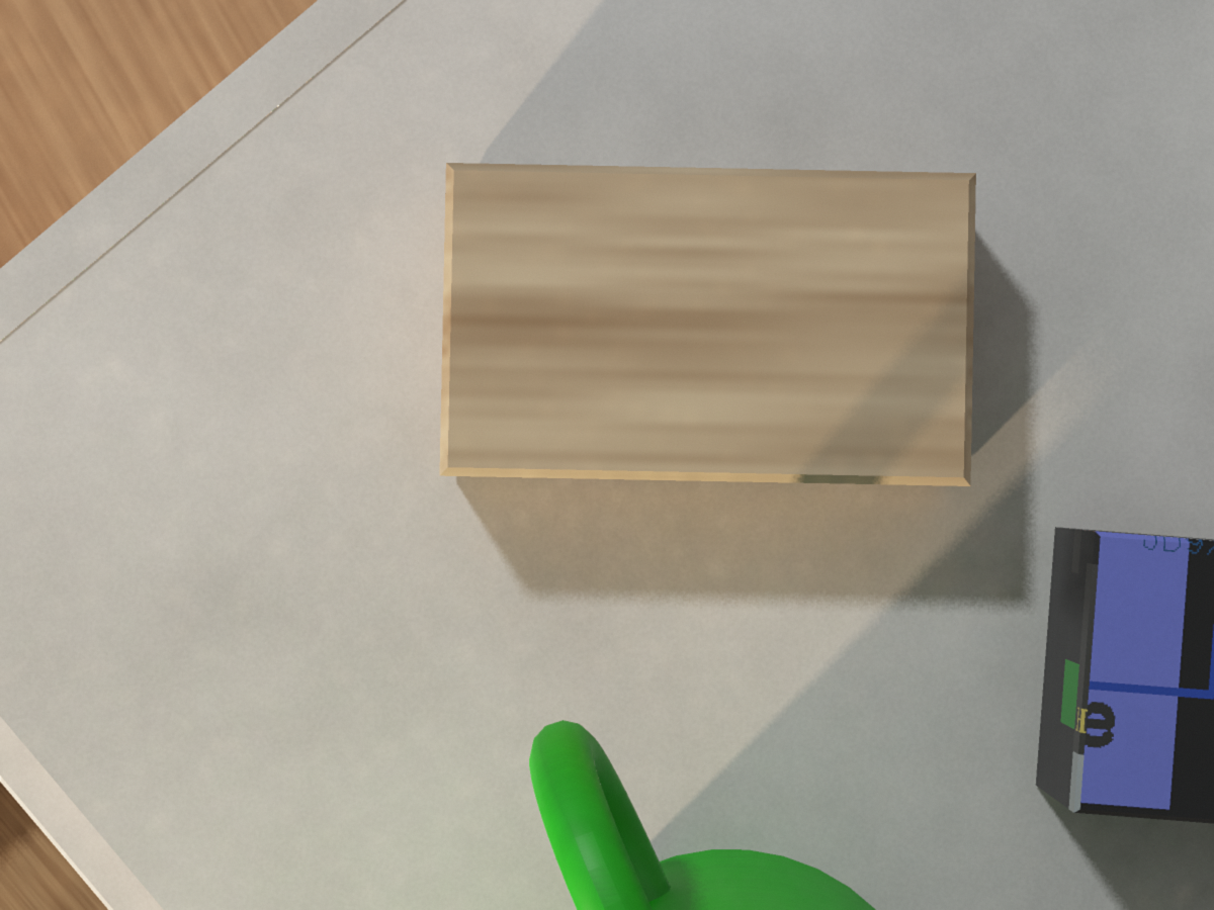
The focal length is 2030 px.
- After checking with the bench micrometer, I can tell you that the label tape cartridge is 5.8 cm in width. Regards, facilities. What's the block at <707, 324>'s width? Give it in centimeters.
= 5.3
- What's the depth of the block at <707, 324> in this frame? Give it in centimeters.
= 34.7
